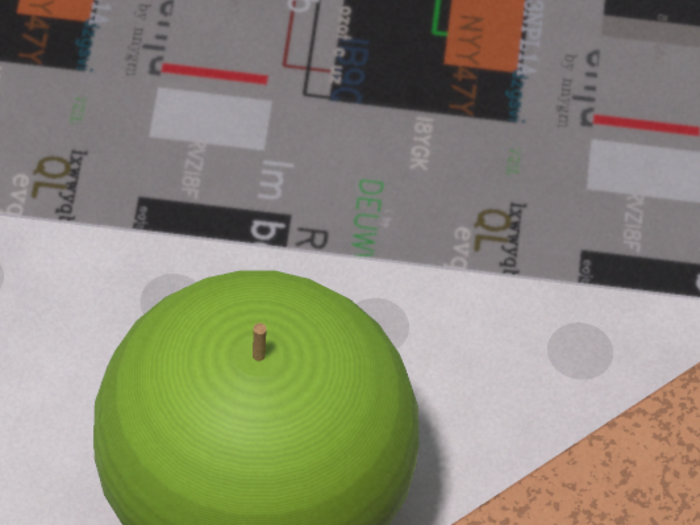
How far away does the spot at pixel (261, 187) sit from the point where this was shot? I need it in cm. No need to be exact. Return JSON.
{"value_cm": 147}
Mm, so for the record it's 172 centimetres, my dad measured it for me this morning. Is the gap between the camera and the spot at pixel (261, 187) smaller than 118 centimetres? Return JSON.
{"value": false}
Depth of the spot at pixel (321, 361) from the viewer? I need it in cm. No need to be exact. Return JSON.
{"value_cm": 76}
